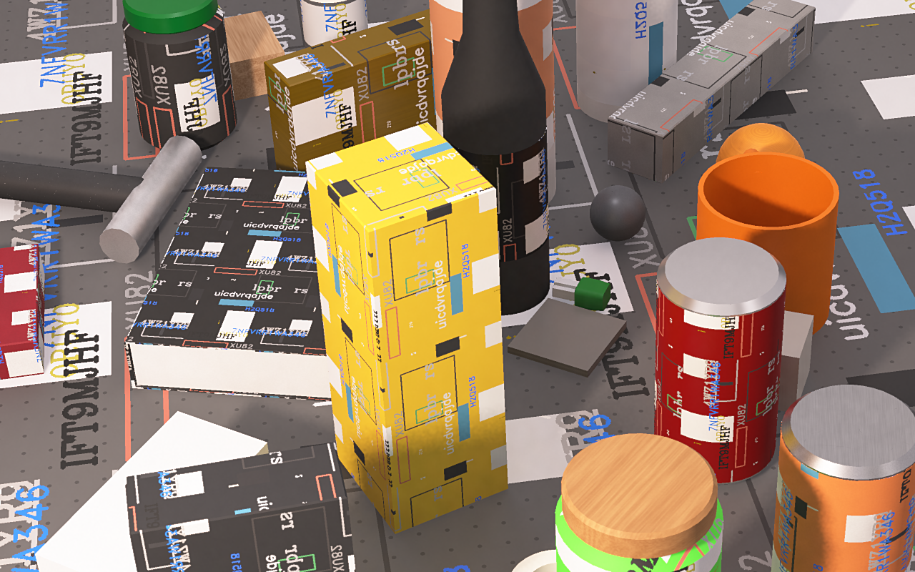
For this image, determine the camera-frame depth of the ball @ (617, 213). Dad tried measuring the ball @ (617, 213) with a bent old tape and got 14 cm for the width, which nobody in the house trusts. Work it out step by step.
Actual span ≈ 3.4 cm
Edge pixels: (590, 213), (645, 213)
Apparent span = 645 - 590 = 55 px
Focal length ≈ 1980 px
Distance = focal length · actual span / apparent span = 1980 · 3.4 / 55 = 122.4 cm
